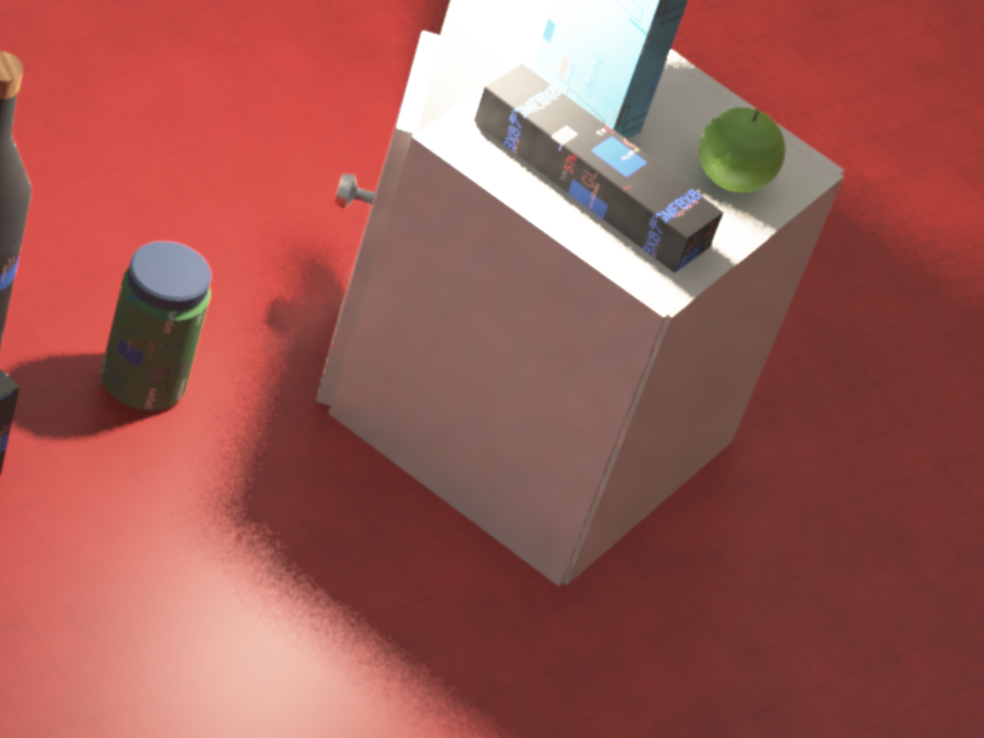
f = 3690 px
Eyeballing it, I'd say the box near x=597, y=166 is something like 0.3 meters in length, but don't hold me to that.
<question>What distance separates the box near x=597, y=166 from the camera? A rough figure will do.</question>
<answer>Roughly 2.6 meters.</answer>
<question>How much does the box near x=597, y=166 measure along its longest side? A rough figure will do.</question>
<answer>About 0.2 meters.</answer>
